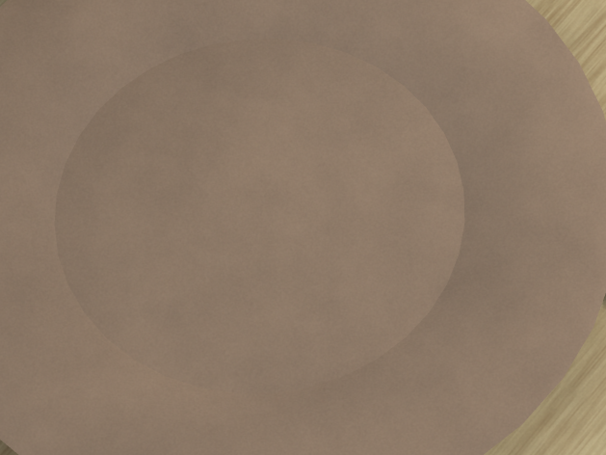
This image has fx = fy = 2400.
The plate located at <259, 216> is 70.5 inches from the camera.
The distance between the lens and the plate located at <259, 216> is 70.5 inches.
